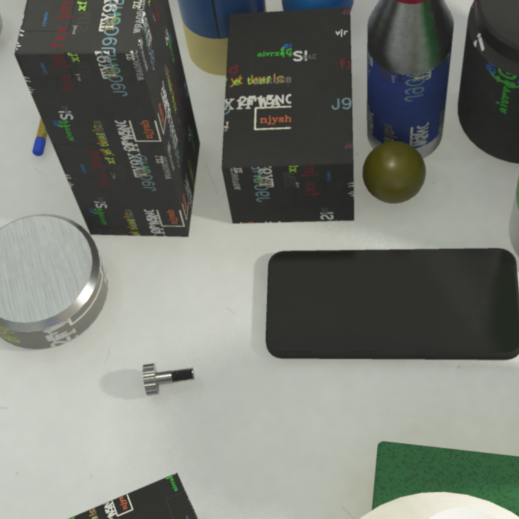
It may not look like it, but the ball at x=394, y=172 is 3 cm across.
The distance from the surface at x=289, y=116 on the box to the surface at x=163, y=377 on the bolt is 13.9 cm.
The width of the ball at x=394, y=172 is 3 cm.
